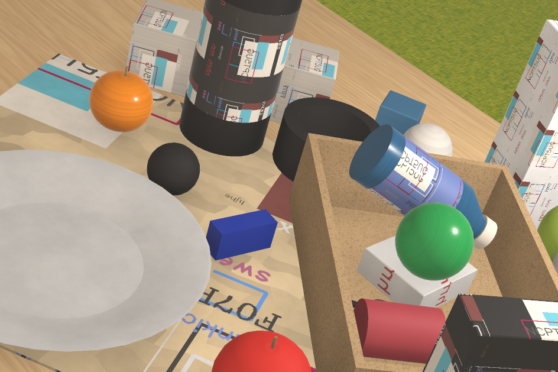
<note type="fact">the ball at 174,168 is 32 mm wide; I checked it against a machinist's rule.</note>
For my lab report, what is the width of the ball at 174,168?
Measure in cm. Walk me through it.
Actual size ≈ 3.2 cm (as stated)
No estimate is needed, so the answer is 3.2 cm.
